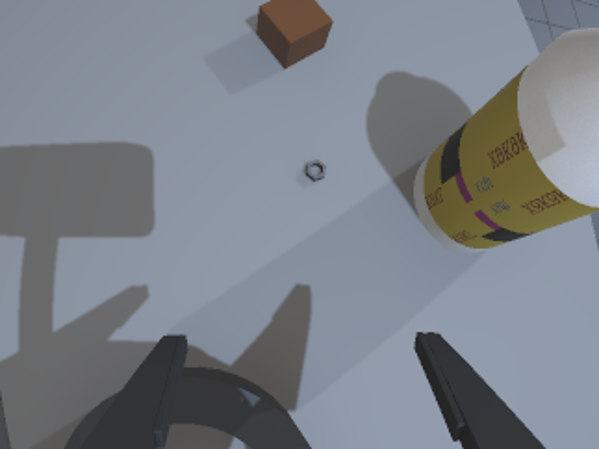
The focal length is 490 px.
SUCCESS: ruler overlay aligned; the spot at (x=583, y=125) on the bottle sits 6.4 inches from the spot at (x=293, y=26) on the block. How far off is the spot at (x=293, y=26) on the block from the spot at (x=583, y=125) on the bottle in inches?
6.4
